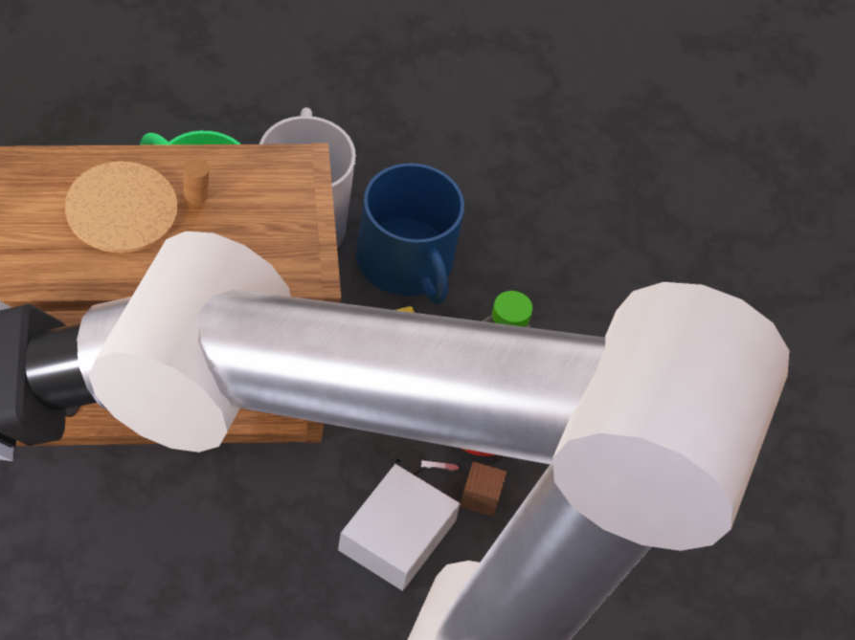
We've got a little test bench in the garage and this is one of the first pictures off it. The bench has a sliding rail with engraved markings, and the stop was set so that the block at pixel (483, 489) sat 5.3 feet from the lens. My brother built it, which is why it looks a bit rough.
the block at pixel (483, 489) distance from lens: 5.3 feet
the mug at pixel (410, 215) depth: 5.9 feet
